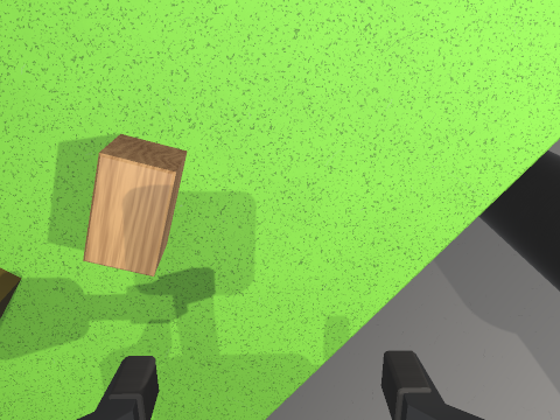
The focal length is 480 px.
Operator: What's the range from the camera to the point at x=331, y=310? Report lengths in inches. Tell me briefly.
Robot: About 11.3 in from the camera.
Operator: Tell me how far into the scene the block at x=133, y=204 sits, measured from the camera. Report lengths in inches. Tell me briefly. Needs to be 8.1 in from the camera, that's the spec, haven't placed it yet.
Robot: Approximately 8.5 in.
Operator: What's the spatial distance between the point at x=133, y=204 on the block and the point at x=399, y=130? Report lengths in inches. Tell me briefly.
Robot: Approximately 5.4 in.
